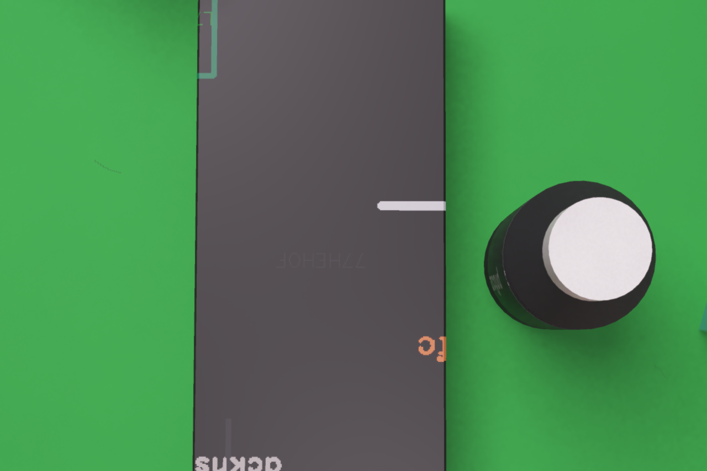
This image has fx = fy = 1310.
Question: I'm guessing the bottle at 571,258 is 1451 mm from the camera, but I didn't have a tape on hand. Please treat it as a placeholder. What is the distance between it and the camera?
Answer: ~381 mm

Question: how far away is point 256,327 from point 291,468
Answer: ~49 mm

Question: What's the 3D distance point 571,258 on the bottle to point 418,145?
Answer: ~91 mm

